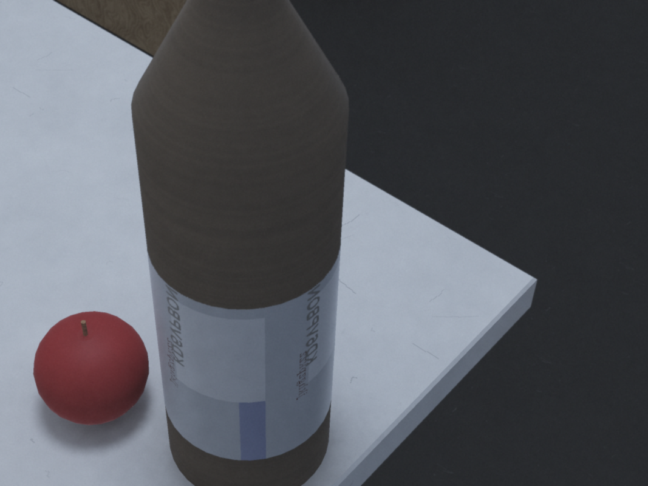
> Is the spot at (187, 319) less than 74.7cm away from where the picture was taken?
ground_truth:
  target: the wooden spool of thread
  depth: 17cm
Yes.
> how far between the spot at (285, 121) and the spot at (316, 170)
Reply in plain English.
I'd say 2.7cm.
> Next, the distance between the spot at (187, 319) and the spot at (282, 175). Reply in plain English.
The distance is about 9.9cm.
